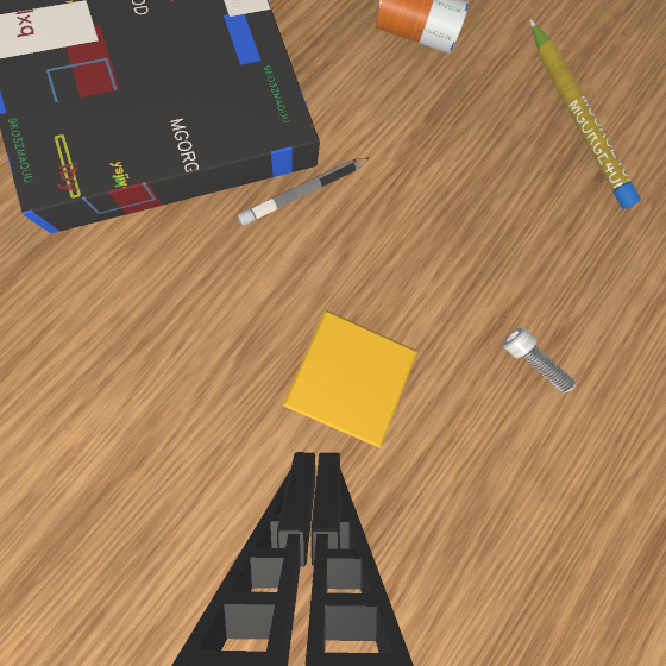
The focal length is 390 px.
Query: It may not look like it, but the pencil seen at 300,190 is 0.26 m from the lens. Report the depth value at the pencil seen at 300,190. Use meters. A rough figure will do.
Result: The depth is 0.26 m.
